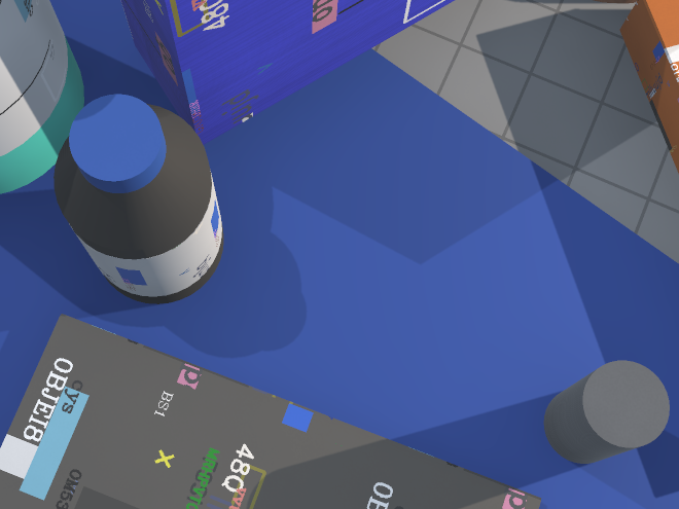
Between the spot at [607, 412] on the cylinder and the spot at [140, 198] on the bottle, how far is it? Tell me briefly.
It's about 178 mm.
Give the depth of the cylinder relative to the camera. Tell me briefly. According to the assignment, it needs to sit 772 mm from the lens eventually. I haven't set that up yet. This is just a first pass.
It's roughly 410 mm from the lens.
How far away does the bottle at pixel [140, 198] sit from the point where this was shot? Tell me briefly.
Around 393 mm.
